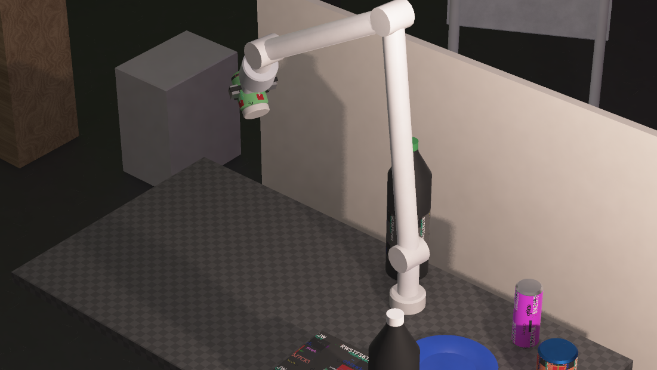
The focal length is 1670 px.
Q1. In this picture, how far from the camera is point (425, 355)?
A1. 3.2 m.

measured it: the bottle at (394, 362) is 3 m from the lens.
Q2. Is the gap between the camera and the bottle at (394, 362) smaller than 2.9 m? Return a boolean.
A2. False

